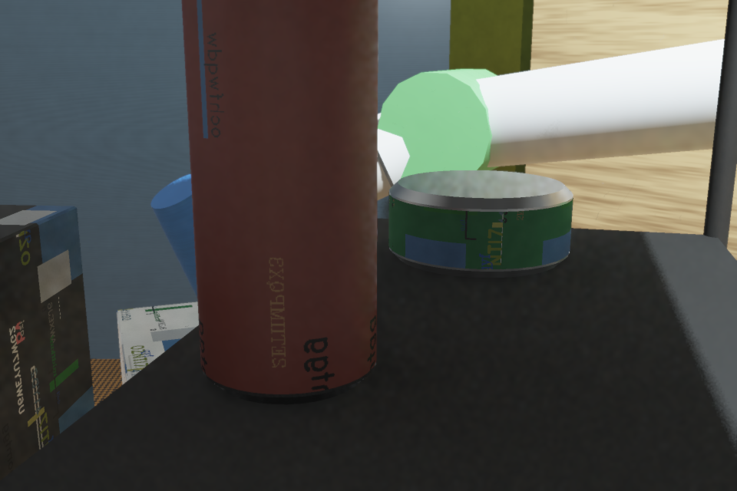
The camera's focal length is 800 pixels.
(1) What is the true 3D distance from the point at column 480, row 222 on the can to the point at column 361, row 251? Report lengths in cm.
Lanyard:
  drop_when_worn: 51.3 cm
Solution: roughly 12.5 cm
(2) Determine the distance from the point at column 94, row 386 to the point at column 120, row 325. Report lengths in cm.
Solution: roughly 215.4 cm
